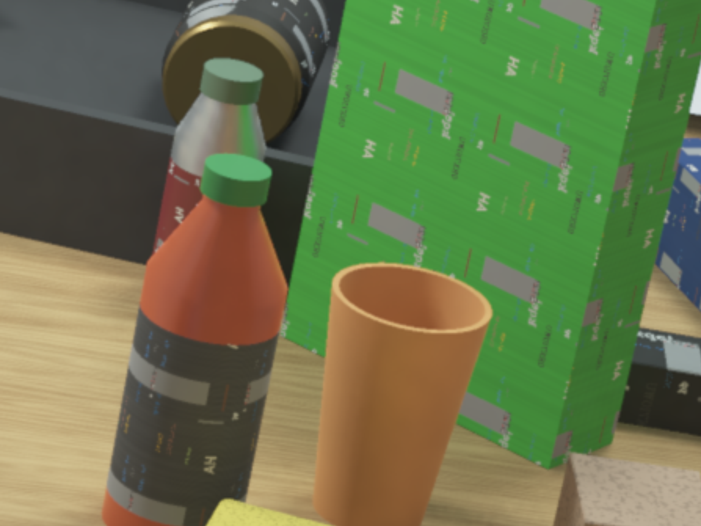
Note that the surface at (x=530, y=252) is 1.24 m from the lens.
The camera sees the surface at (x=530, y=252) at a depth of 1.24 m.
